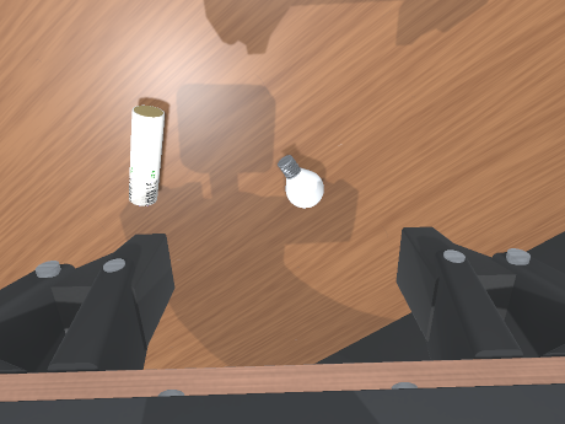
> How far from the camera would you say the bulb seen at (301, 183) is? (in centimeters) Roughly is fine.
23 centimetres.
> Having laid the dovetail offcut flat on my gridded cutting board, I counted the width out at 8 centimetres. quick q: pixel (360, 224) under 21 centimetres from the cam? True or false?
False.
